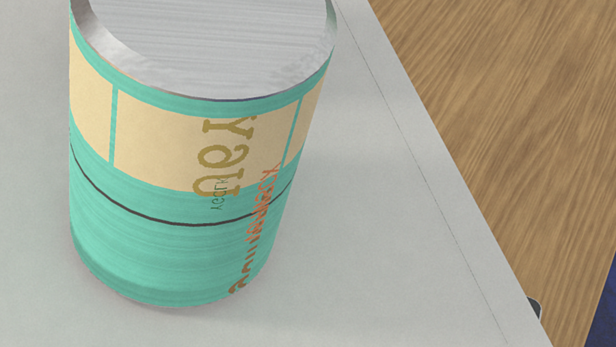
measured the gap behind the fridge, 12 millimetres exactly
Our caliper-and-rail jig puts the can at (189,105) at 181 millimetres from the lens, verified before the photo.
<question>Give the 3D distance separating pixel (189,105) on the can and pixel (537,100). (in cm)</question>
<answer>Roughly 66.8 cm.</answer>
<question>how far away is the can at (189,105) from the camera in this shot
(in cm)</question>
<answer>18.1 cm.</answer>
